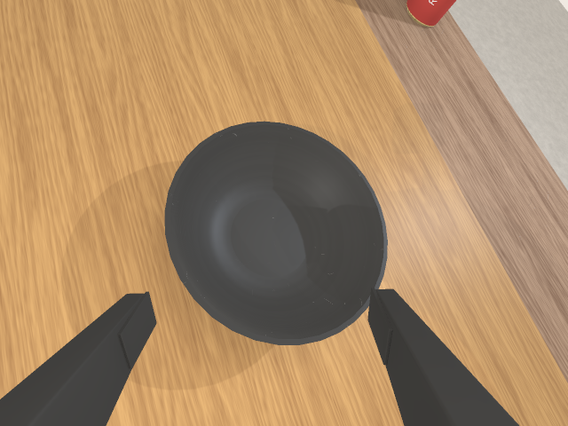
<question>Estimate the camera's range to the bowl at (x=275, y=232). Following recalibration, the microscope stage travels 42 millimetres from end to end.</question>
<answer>222 millimetres</answer>
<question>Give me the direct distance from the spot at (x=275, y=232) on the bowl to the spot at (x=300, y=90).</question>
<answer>153 millimetres</answer>
